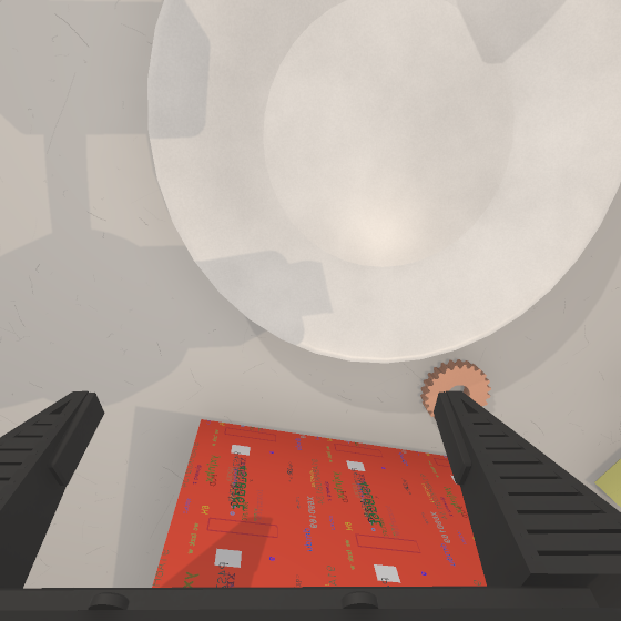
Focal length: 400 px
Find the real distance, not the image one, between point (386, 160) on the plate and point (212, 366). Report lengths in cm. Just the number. 13.1
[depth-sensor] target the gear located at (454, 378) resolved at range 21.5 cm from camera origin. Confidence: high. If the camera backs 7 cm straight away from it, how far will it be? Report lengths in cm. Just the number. 28.5
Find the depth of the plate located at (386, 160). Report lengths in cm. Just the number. 18
